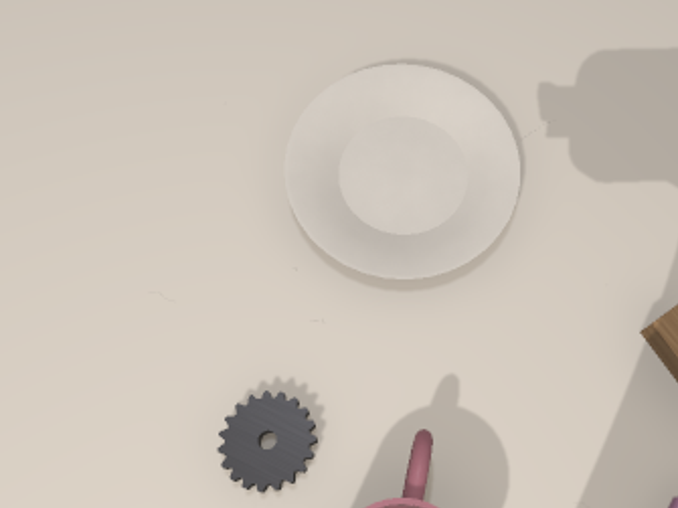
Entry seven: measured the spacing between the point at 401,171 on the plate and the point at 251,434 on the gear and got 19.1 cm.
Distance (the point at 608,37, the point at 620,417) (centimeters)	28.3
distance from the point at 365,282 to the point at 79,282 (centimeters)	17.5
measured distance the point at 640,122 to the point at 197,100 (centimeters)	31.7
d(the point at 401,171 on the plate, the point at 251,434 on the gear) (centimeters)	19.1
